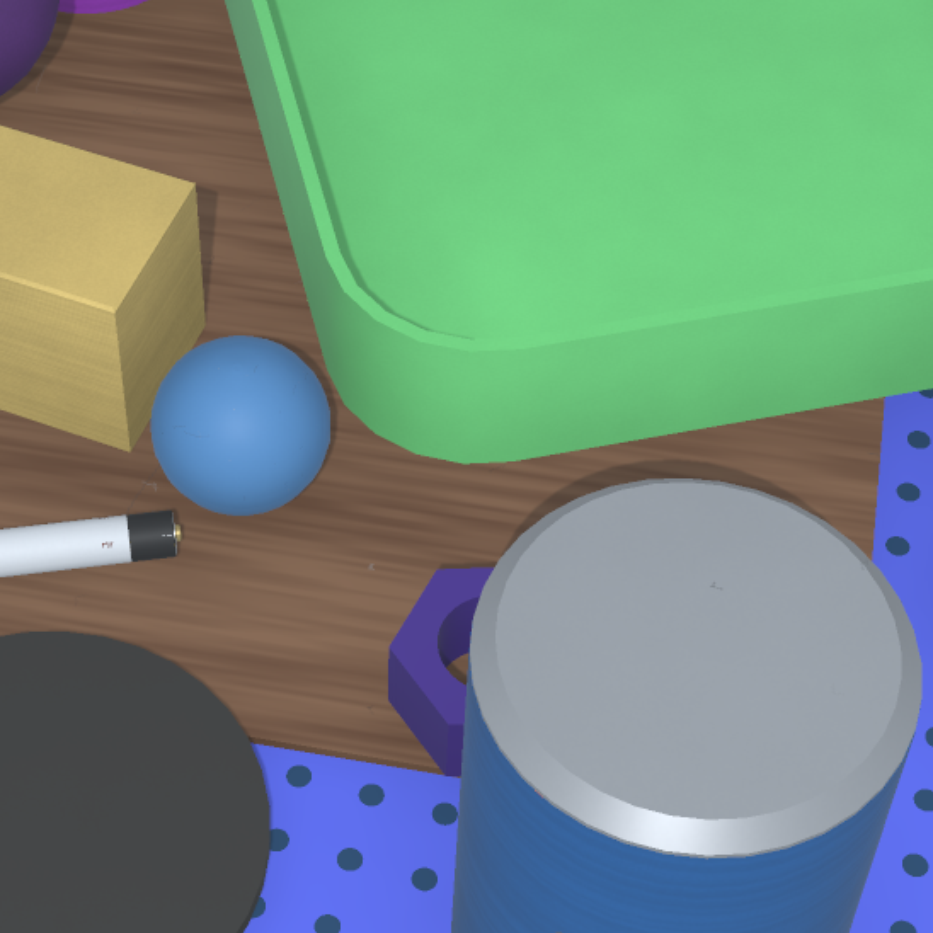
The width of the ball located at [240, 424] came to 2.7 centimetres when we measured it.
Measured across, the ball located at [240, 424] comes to 2.7 centimetres.
